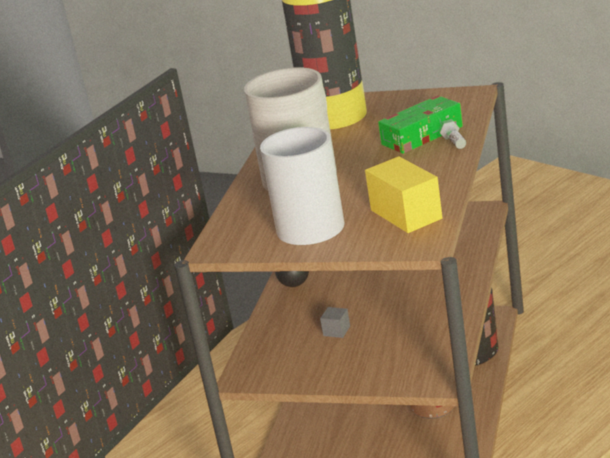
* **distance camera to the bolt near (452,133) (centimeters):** 131.5
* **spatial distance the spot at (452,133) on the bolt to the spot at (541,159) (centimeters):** 221.9
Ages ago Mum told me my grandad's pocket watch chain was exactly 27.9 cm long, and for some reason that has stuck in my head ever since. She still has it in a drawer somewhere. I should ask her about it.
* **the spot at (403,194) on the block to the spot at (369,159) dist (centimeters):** 18.1
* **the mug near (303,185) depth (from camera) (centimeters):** 115
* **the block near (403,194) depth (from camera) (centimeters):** 115
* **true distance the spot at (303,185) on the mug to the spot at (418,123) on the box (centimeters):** 22.3
